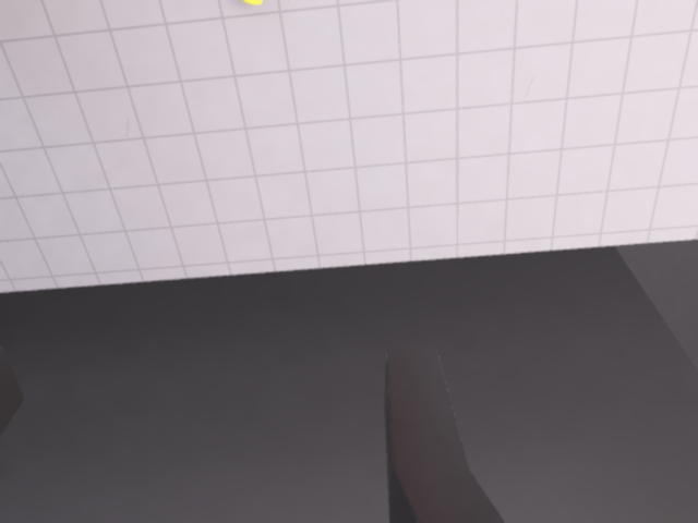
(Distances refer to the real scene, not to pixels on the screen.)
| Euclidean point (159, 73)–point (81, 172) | 6.7 cm. |
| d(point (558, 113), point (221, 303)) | 30.7 cm. |
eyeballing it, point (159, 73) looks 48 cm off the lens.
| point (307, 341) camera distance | 43.1 cm. |
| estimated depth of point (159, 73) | 26 cm. |
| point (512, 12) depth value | 24.4 cm. |
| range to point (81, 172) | 28.8 cm. |
